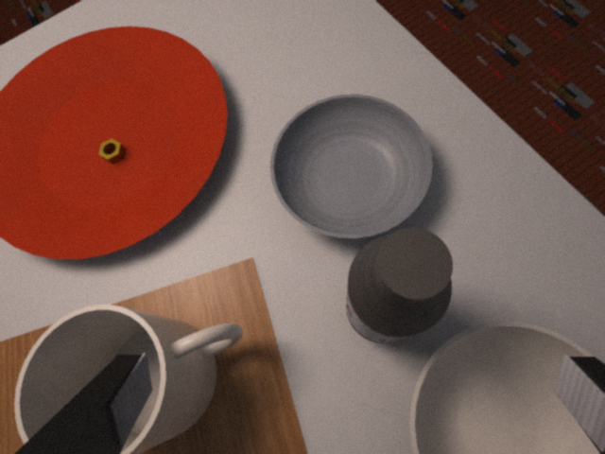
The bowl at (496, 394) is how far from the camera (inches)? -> 10.5
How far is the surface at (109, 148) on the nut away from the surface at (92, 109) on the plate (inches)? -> 2.3
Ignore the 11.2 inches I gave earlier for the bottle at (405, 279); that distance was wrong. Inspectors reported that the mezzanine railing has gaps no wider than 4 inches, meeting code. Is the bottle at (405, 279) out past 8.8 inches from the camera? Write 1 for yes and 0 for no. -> 0
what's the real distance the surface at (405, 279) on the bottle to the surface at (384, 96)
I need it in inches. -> 10
